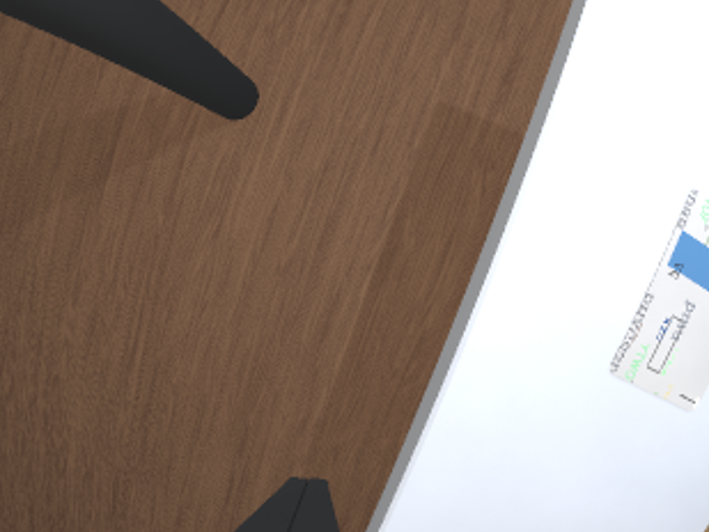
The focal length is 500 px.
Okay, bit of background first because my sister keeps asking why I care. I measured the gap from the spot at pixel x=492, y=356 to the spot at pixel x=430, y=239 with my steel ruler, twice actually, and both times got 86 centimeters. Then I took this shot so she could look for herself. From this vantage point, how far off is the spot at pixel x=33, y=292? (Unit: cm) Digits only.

114

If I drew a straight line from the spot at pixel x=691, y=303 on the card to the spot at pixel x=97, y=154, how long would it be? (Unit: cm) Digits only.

122

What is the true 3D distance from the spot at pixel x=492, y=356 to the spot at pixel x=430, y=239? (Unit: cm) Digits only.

86

